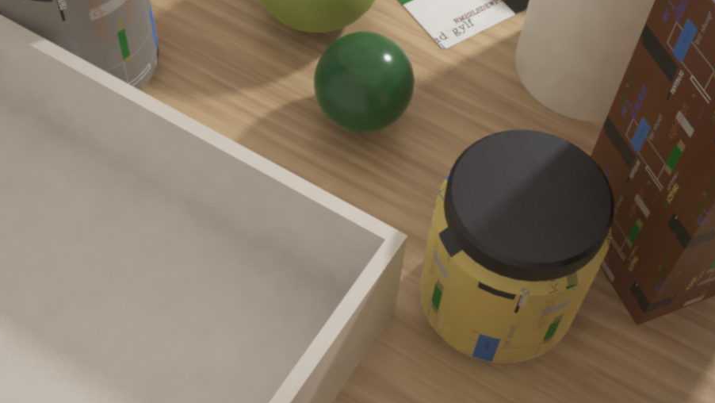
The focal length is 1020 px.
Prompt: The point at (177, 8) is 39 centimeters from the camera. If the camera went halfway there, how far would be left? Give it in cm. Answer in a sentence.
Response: That comes to 19.5 centimetres.

